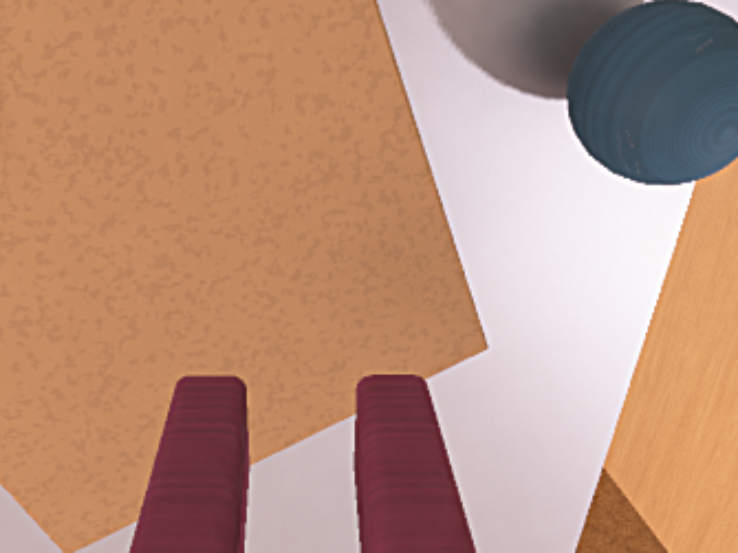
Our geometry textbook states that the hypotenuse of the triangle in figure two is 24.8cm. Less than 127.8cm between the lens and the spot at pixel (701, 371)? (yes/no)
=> no
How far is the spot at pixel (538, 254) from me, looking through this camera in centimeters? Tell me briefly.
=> About 25cm from the camera.
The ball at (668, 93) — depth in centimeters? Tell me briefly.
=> Looks like 18.3cm.
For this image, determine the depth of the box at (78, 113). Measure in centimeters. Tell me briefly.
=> About 12.3cm.
